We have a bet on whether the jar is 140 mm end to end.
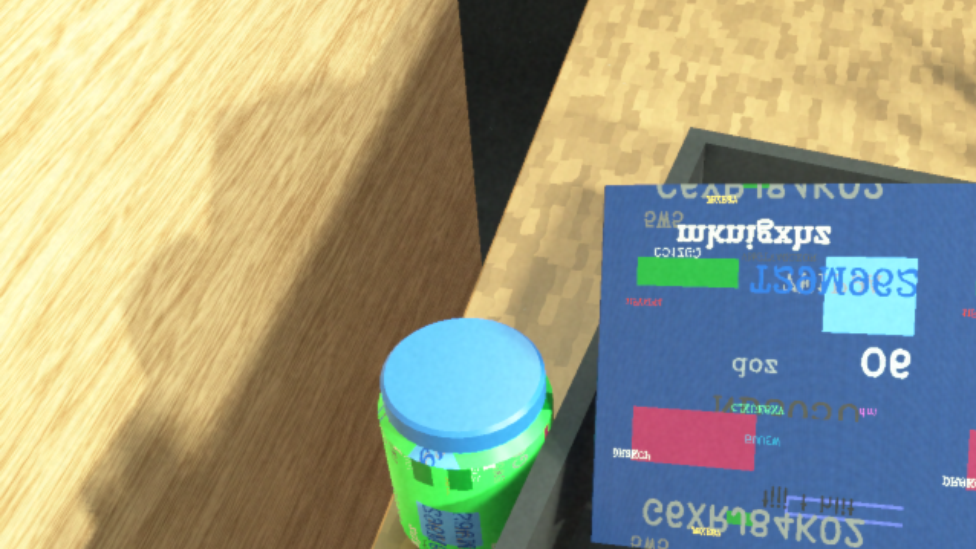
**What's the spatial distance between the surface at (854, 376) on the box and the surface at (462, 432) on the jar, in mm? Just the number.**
171

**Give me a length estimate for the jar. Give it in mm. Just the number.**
115

